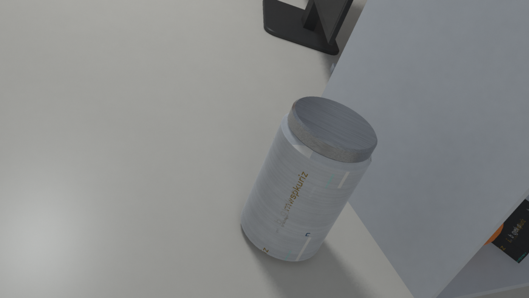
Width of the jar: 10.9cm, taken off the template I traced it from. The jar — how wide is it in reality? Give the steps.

True span = 10.9 cm (given)
There's nothing to calculate: the width is 10.9 cm.
